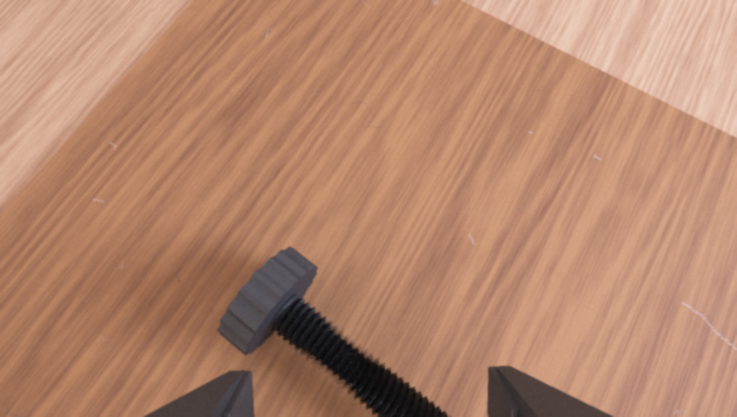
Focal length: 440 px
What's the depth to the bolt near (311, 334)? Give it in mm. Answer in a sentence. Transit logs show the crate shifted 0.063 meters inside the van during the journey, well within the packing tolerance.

The bolt near (311, 334) is at a depth of 183 mm.

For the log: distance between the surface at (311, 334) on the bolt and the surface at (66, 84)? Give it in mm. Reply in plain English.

Straight-line distance, the surface at (311, 334) on the bolt to the surface at (66, 84): 205 mm.

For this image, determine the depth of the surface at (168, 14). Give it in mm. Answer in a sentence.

Measured from the camera, the surface at (168, 14) is 268 mm away.

